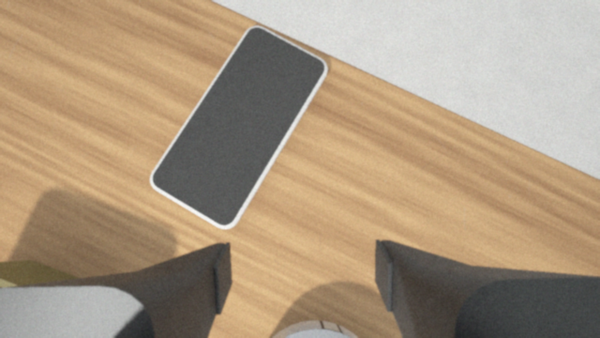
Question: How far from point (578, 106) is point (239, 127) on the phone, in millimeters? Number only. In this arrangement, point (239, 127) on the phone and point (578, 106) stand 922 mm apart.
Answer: 922

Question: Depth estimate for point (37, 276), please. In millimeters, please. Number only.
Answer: 197

